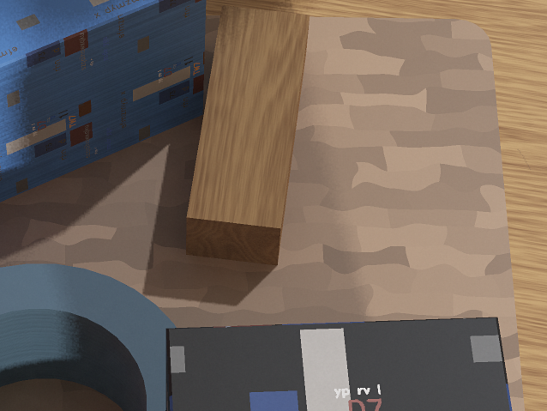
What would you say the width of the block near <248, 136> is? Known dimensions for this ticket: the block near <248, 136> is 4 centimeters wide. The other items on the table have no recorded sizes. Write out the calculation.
Actual size ≈ 4.0 cm, as given
No estimate is needed, so the answer is 4.0 cm.
